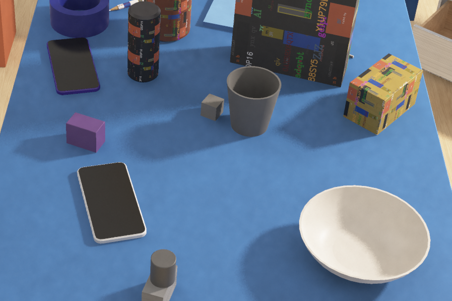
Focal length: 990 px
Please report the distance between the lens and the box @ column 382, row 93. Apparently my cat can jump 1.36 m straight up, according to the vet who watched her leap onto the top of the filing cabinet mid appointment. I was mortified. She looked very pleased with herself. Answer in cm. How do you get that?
Actual span ≈ 13.9 cm
Edges: (349, 120), (414, 66)
Span in pixels = √((414 - 349)² + (120 - 66)²) = 85 px
Depth = focal length × actual span / span in pixels = 990 × 13.9 / 85 = 161.9 cm
